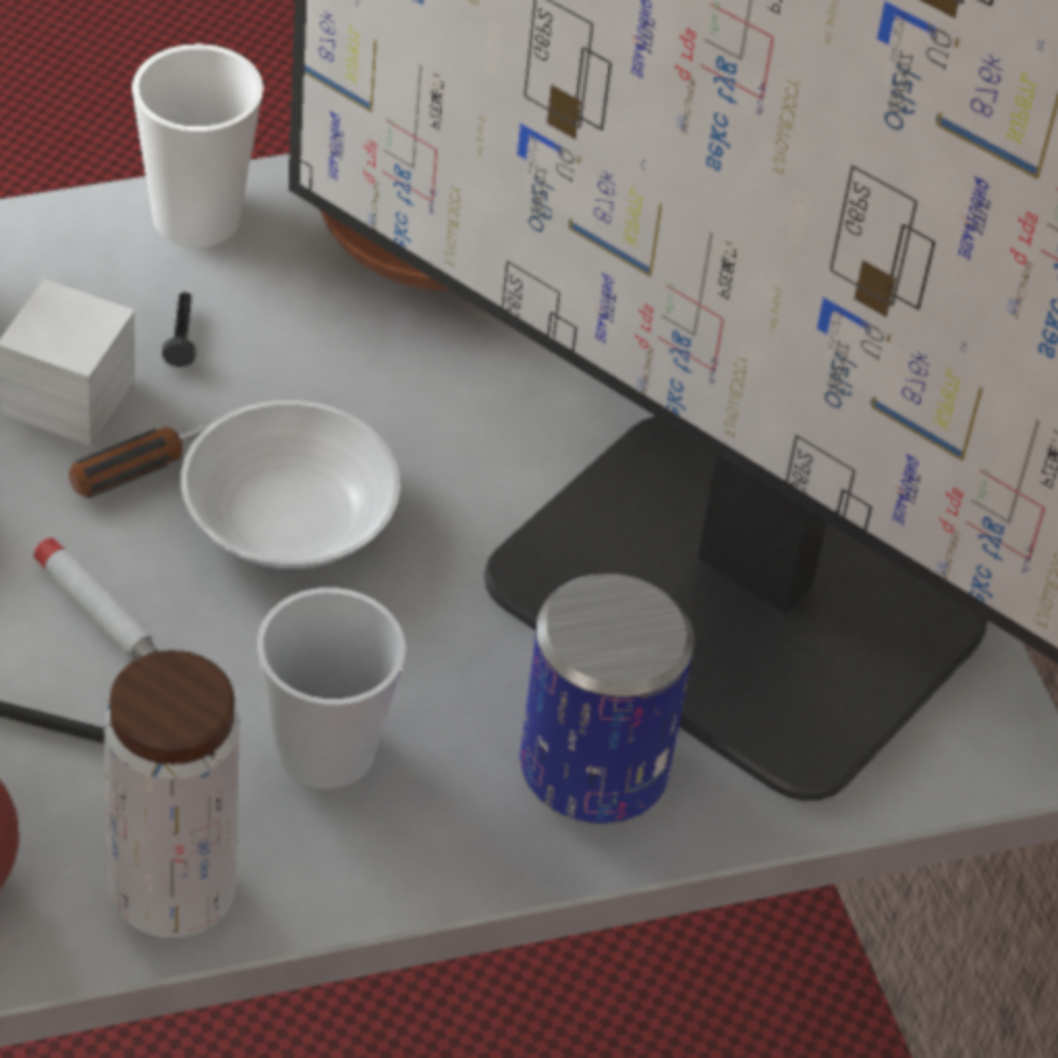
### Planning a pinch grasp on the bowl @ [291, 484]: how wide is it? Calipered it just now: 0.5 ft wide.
0.5 ft

